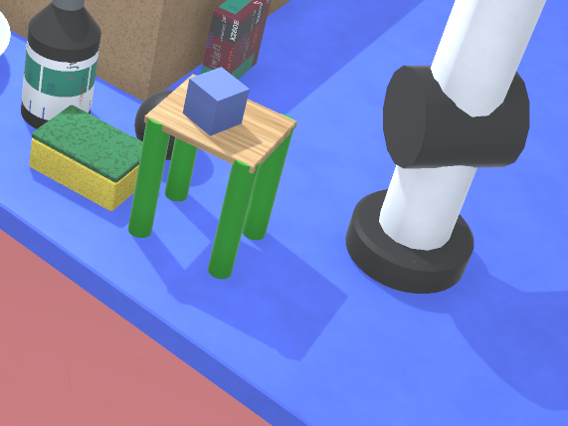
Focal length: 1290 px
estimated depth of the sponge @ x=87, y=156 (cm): 115.1
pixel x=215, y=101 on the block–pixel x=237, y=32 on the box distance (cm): 26.7
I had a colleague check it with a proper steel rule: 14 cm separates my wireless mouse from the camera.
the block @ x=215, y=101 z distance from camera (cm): 104.5
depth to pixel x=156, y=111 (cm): 107.6
